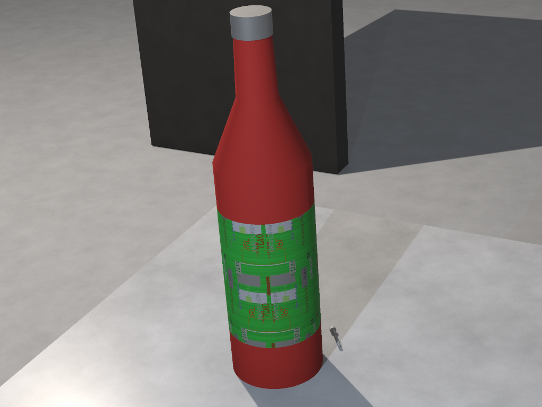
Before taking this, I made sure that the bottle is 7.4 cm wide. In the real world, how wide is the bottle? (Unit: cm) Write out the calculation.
Physical size = 7.4 cm, as given
Answer: 7.4 cm
